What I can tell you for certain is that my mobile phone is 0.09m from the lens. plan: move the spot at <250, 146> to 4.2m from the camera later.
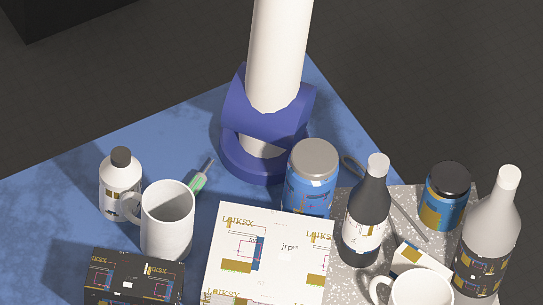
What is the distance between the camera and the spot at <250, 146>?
2.6m or so.
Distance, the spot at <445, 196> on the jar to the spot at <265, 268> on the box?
Roughly 0.3m in a straight line.
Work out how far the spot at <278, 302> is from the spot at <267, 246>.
It's about 0.1m.
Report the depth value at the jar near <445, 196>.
Estimated at 2.5m.
